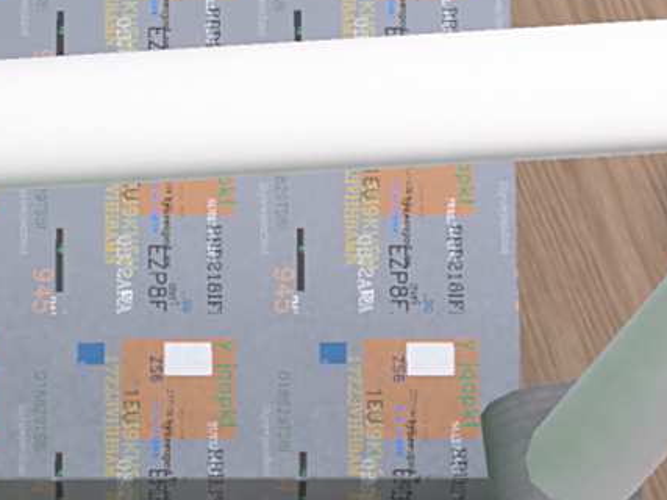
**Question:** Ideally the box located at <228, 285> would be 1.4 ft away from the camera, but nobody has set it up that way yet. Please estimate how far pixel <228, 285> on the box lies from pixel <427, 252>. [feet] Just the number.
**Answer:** 0.3

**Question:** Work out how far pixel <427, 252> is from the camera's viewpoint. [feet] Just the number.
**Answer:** 8.8

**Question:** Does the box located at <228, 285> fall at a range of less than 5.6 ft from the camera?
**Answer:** no

